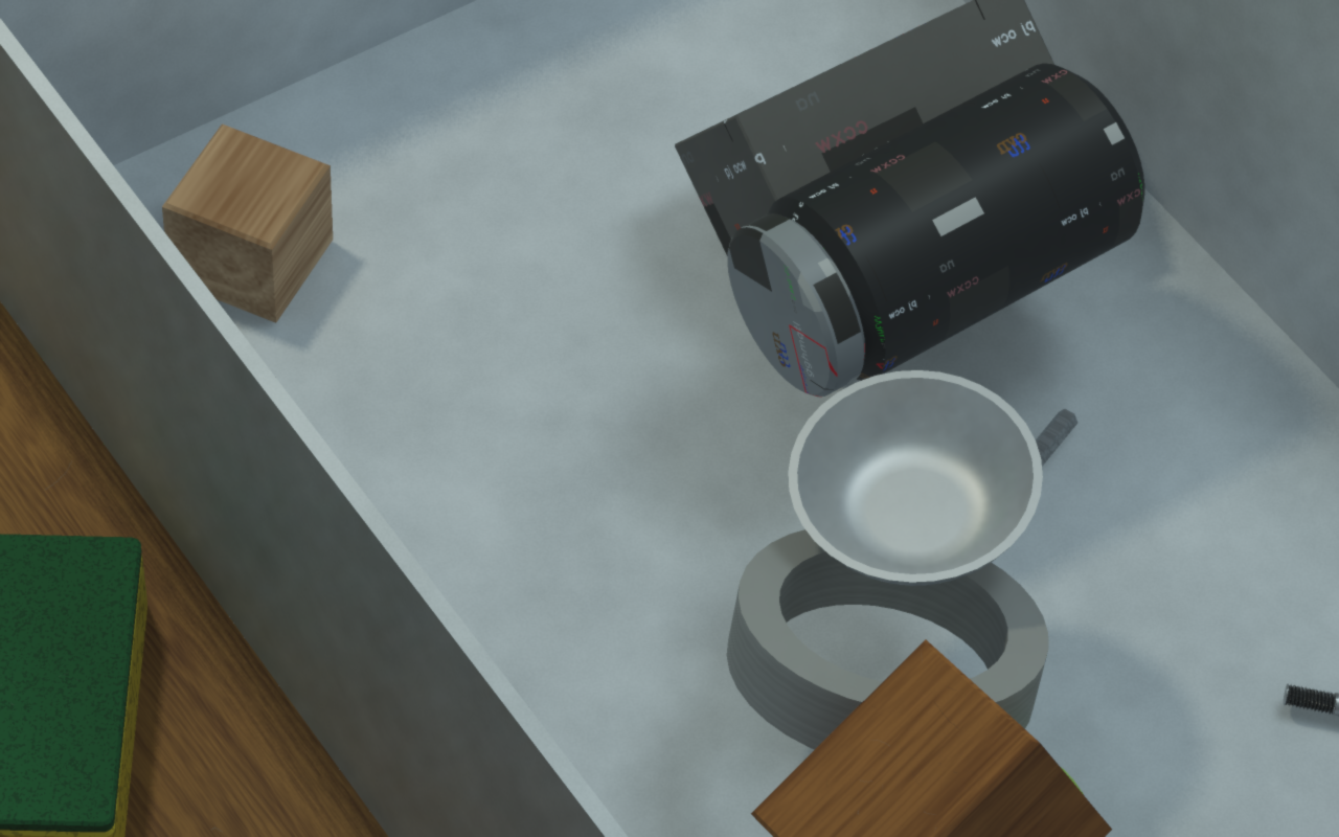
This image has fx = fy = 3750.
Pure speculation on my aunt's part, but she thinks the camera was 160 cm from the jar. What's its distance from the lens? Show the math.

Actual size ≈ 6.9 cm
Edge pixels: (892, 140), (983, 317)
Size in pixels = √((983 − 892)² + (317 − 140)²) = 199 px
Depth = focal length × actual size / size in pixels = 3750 × 6.9 / 199 = 130.0 cm
